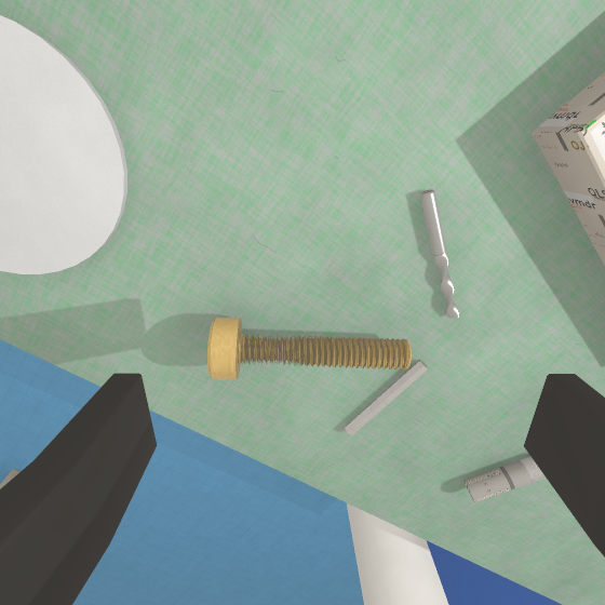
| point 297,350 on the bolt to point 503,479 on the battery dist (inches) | 6.8 |
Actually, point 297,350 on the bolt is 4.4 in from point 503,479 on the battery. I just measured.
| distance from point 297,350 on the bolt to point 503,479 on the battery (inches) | 4.4 |
